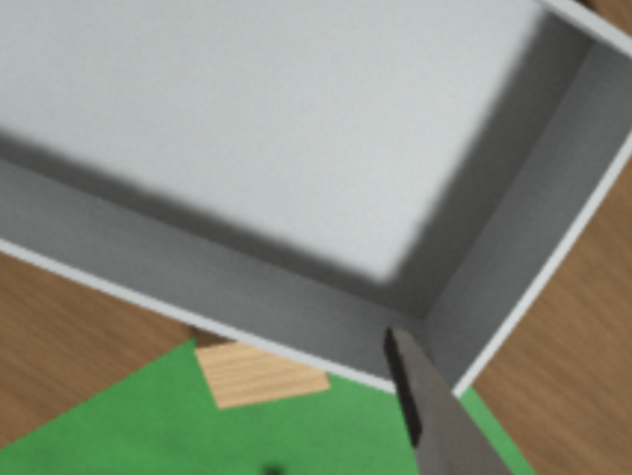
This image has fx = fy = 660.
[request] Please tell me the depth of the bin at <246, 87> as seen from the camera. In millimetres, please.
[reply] 318
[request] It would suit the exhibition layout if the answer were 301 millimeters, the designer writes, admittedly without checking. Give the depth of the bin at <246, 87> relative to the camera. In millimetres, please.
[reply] 318
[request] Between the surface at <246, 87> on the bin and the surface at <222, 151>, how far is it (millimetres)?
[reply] 37
